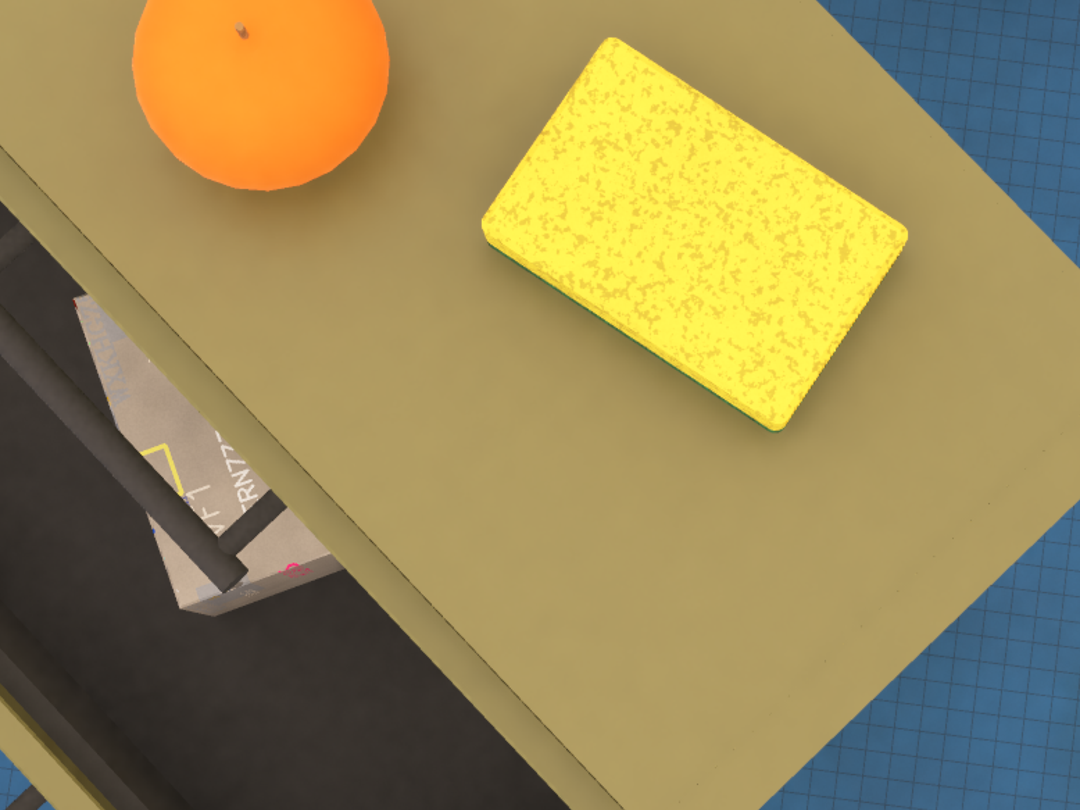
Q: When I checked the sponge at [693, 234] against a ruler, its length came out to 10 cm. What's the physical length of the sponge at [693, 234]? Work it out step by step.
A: Actual size = 10.0 cm (given)
No estimate is needed, so the answer is 10.0 cm.
